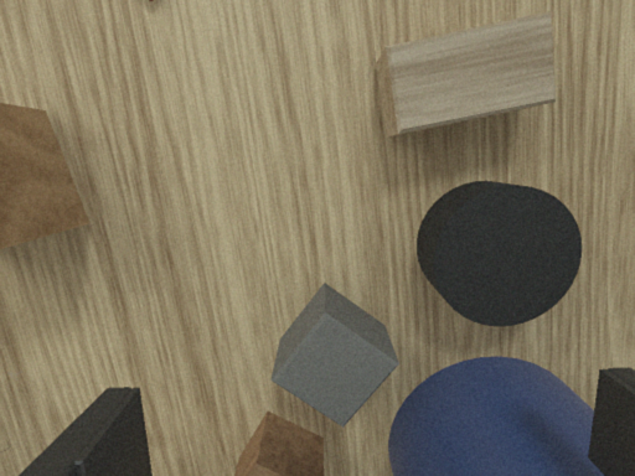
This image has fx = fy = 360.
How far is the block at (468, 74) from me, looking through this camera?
0.104 m
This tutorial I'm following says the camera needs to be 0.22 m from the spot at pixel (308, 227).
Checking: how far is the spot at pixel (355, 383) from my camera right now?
0.117 m
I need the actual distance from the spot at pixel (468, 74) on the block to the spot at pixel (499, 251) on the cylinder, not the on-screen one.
0.054 m
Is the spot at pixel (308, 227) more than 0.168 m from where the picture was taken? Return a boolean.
False
